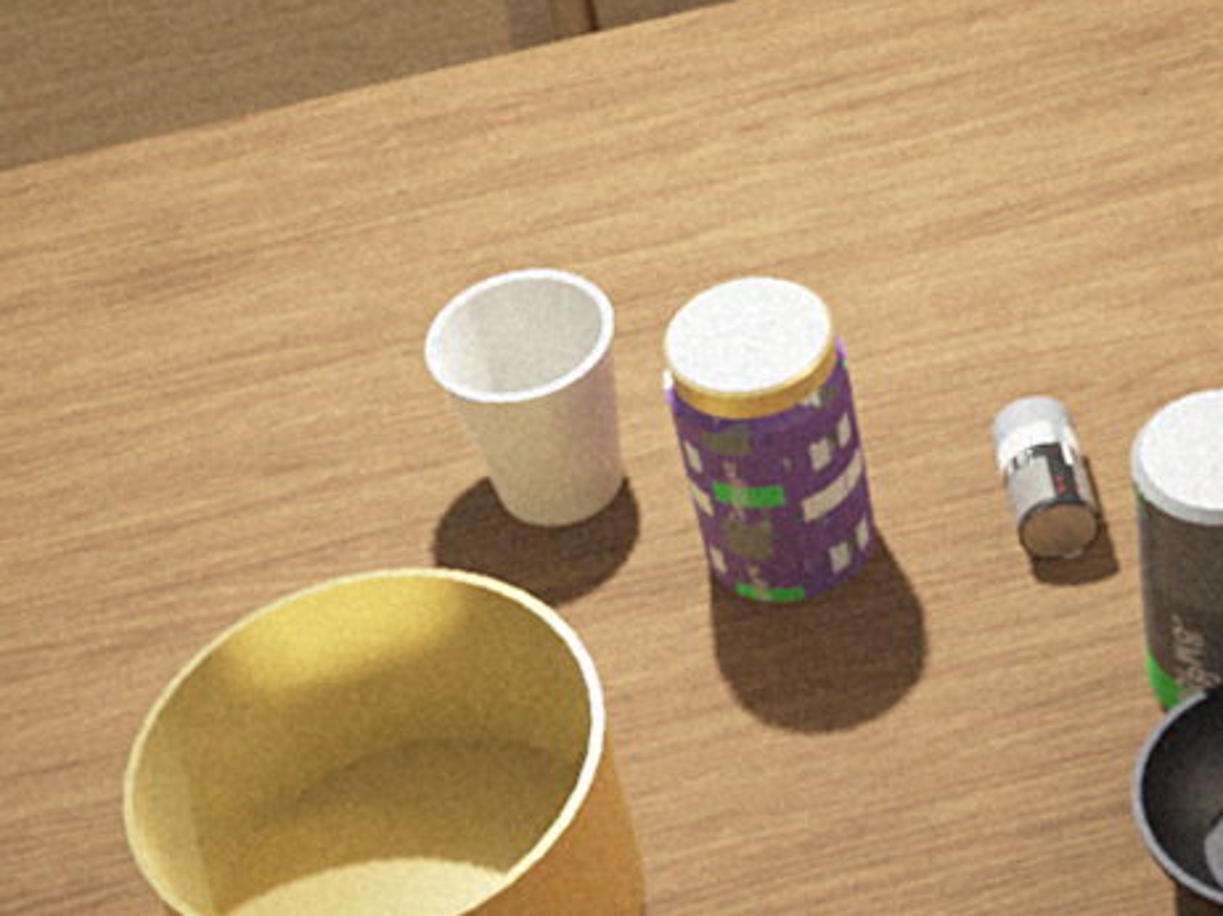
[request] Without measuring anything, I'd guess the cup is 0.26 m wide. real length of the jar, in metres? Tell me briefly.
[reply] Along its longest axis, the jar measures 0.129 m.
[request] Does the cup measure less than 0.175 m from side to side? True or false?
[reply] True
